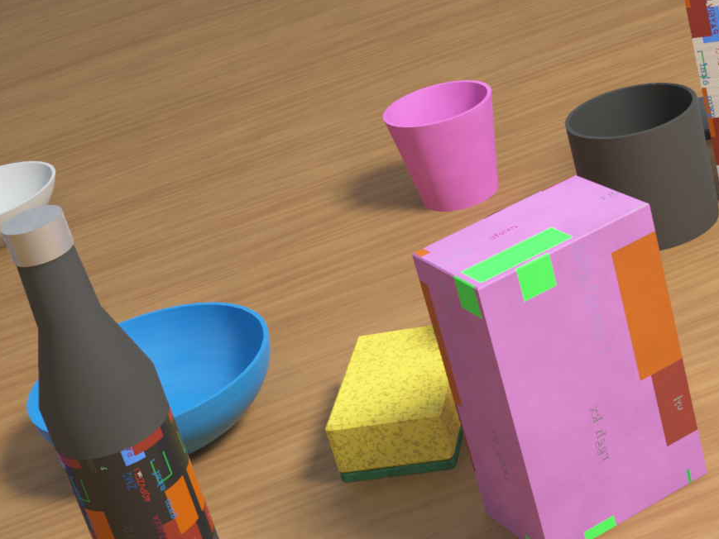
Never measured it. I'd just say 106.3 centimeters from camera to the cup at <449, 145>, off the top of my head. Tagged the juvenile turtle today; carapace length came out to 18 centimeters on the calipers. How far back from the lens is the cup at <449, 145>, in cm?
119.7
